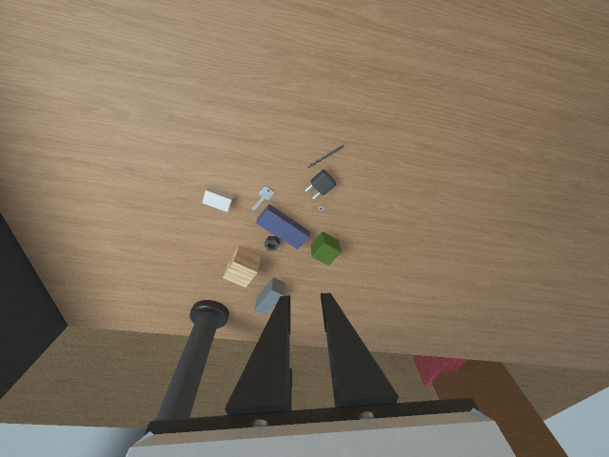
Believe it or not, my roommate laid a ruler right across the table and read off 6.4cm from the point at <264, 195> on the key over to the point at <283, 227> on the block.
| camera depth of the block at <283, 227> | 41.6cm |
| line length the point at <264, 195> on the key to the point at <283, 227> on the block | 6.4cm |
